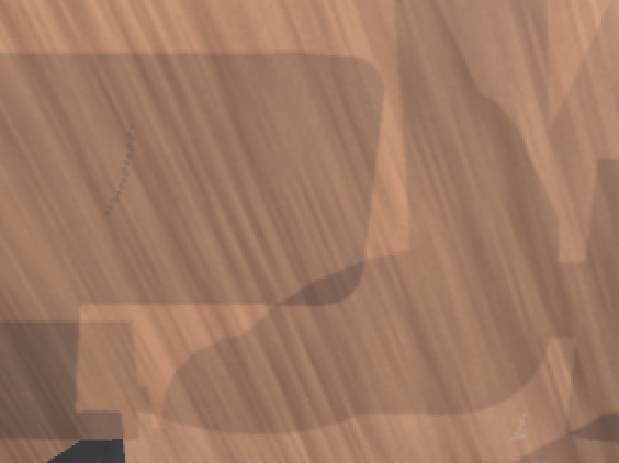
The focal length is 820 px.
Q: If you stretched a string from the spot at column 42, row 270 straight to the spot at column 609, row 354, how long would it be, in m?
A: about 0.082m
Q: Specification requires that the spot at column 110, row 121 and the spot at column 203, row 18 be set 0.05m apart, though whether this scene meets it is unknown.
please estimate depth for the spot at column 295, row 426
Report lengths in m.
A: about 0.125m
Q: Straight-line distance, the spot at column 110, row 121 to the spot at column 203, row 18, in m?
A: about 0.019m
